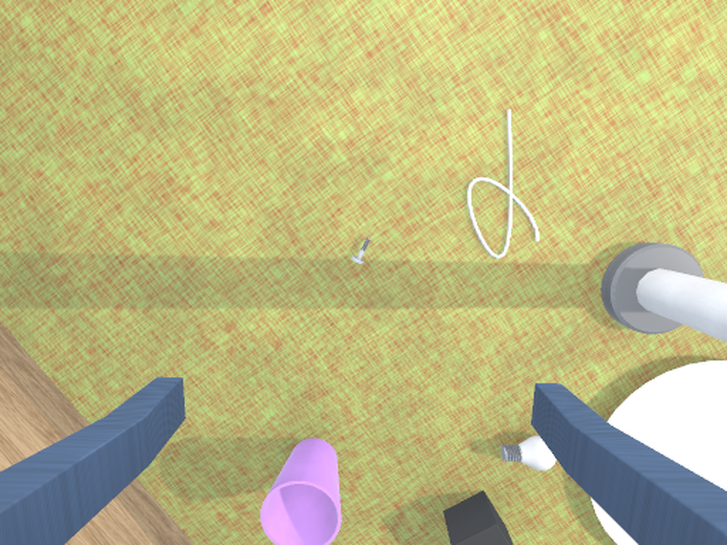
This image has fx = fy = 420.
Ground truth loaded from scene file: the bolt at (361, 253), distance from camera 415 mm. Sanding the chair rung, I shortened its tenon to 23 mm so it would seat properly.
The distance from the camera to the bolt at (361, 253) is 415 mm.
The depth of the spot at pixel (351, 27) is 390 mm.
